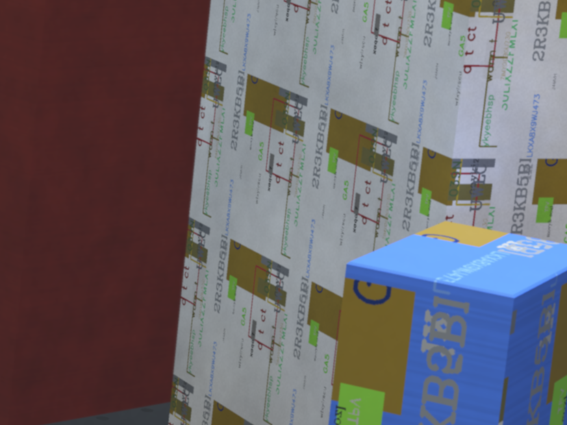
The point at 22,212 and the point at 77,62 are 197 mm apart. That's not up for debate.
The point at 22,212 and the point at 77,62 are 197 mm apart.
